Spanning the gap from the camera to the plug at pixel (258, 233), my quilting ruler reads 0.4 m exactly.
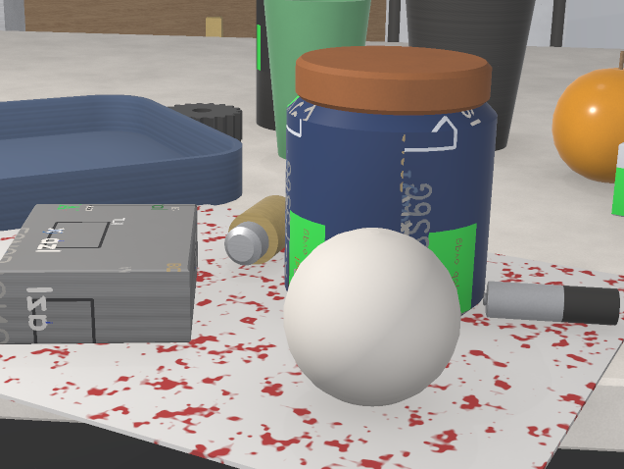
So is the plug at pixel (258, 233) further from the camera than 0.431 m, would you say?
No

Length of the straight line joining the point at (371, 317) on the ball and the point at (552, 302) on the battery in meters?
0.105 m

